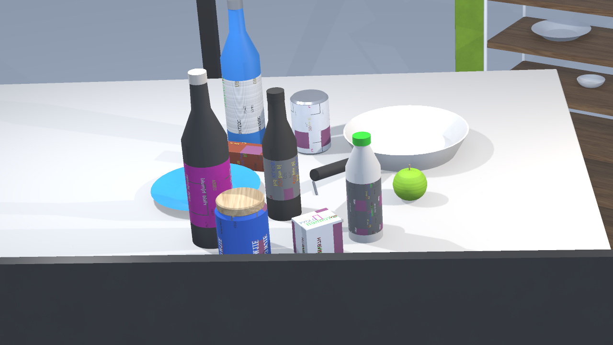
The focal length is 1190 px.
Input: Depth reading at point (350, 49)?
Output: 5.2 metres
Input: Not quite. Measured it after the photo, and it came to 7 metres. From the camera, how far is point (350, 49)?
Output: 7 metres
